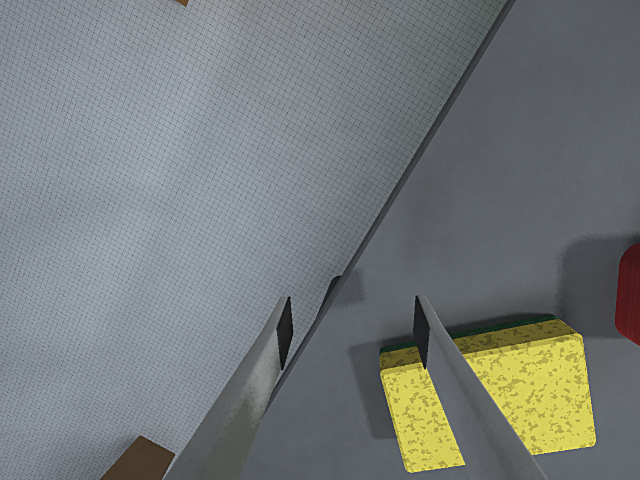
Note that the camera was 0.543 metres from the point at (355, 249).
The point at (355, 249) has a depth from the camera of 0.543 metres.
